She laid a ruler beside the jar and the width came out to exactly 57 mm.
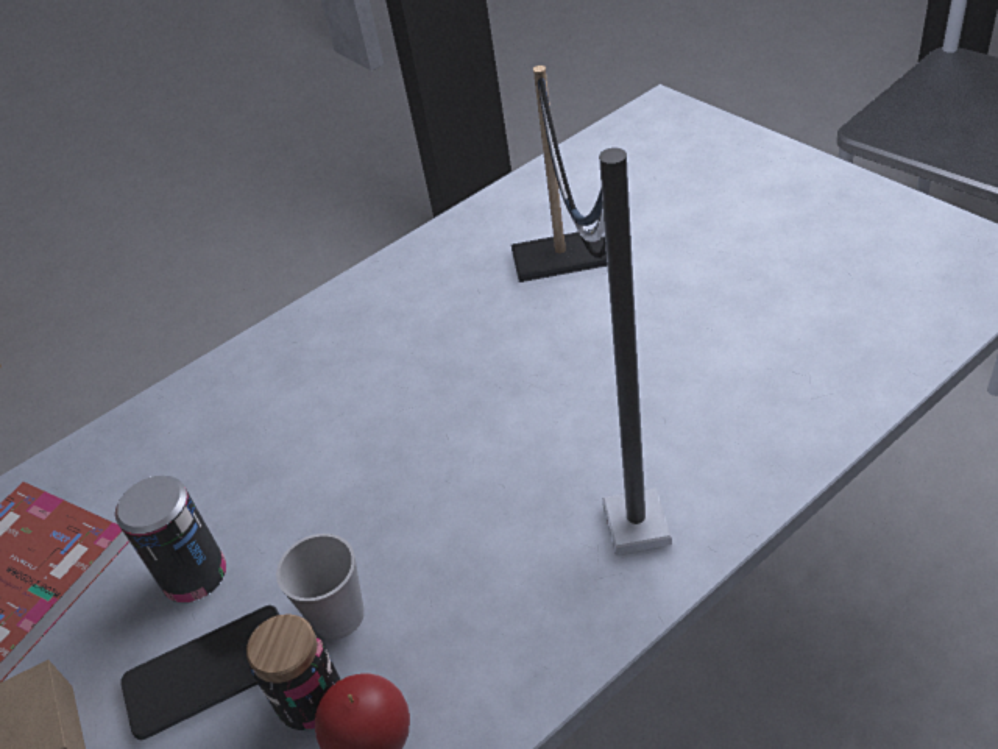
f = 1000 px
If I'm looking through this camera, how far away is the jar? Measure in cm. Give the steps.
Physical span = 5.7 cm (your figure)
Edge pixels: (263, 690), (326, 652)
Span in pixels = √((326 - 263)² + (690 - 652)²) = 74 px
Distance from the camera = focal length · physical span / span in pixels = 1000 · 5.7 / 74 = 77.0 cm
